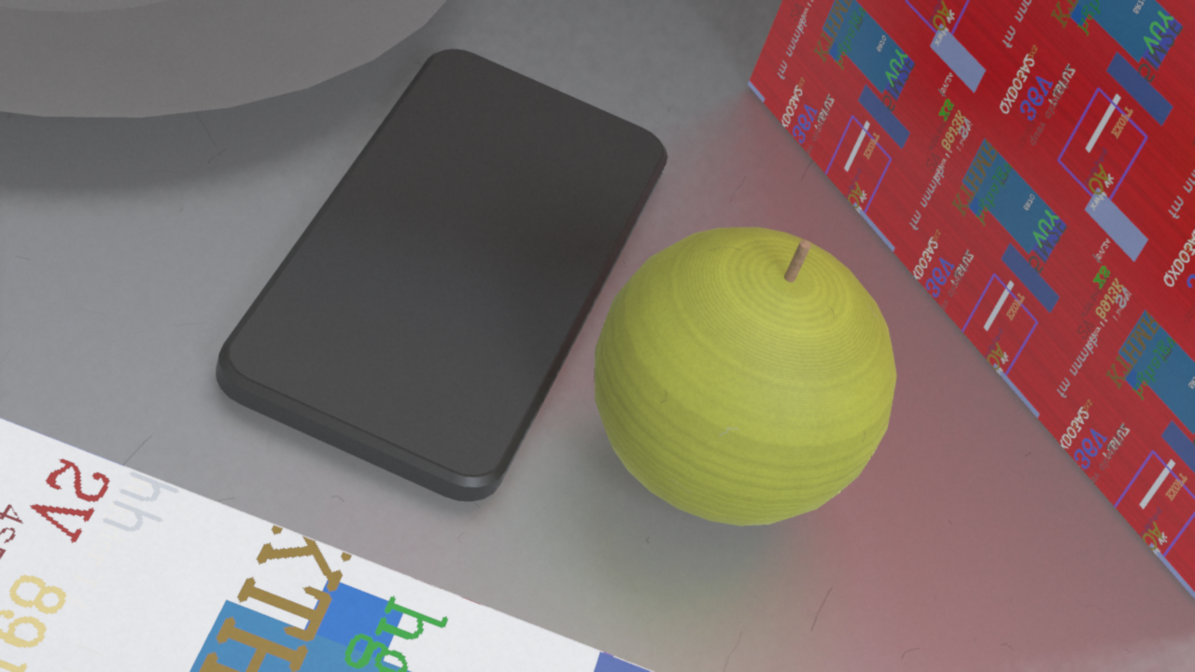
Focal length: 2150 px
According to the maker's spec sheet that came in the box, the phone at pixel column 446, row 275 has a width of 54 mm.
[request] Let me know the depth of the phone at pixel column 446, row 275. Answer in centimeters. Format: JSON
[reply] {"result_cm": 39.9}
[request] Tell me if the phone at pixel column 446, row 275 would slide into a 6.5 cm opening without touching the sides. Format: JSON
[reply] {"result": true}
